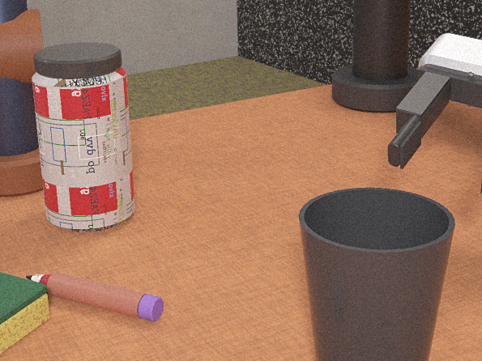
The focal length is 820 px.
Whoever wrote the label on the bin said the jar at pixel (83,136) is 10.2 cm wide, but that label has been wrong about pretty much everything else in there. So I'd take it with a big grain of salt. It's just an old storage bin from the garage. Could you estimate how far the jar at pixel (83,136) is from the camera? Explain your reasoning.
Actual size ≈ 7.5 cm
Endpoints: (38, 141), (130, 132)
Size in the image = √((130 − 38)² + (141 − 132)²) = 92 px
Distance from the camera = focal length × actual size / size in the image = 820 × 7.5 / 92 = 66.8 cm
